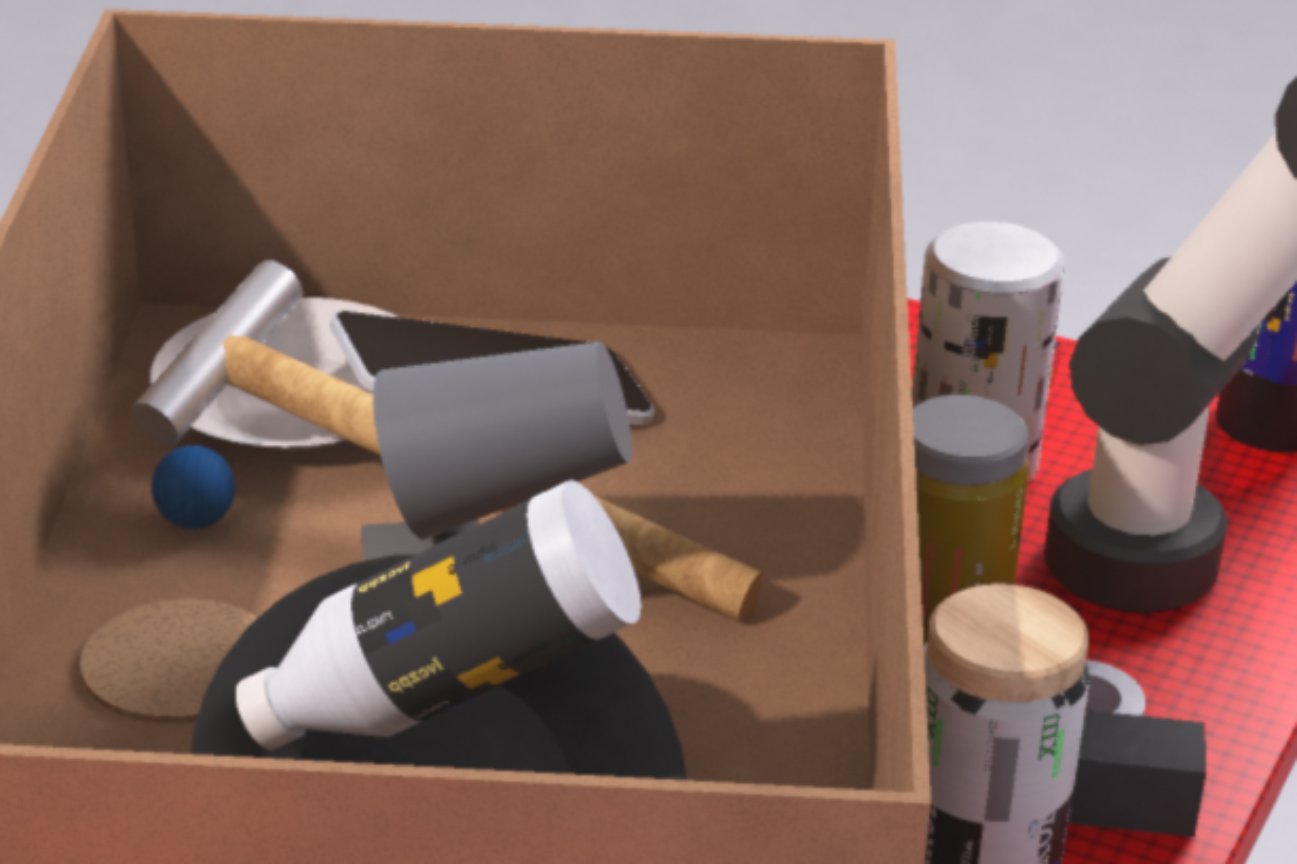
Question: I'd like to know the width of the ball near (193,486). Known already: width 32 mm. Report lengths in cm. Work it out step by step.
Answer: Actual span ≈ 3.2 cm (given)
There's nothing to calculate: the width is 3.2 cm.
